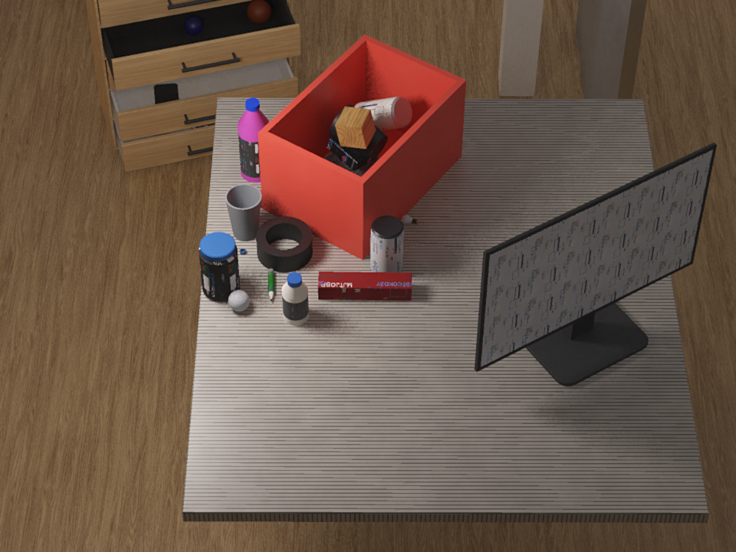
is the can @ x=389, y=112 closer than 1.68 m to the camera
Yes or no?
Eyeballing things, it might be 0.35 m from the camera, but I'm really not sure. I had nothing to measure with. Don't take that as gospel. No
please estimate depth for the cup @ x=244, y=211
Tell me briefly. Measured from the camera, the cup @ x=244, y=211 is 3.64 m away.
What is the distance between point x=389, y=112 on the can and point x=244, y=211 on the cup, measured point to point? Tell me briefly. Straight-line distance, point x=389, y=112 on the can to point x=244, y=211 on the cup: 0.38 m.
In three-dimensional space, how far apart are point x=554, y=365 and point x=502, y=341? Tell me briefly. Point x=554, y=365 and point x=502, y=341 are 0.17 m apart.
